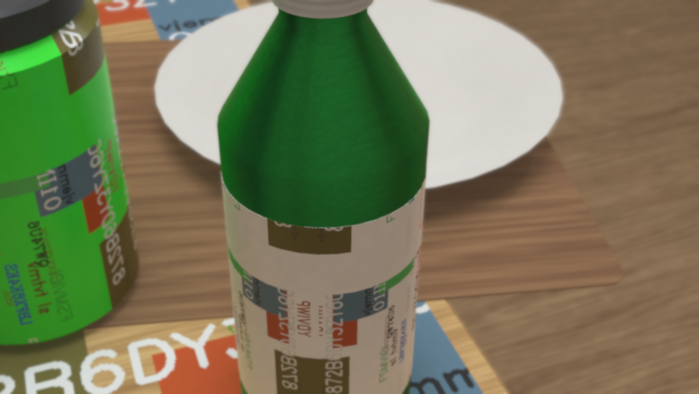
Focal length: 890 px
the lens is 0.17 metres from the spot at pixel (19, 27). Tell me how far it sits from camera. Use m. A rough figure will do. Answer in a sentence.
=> The scene depth at the spot at pixel (19, 27) is 0.17 metres.
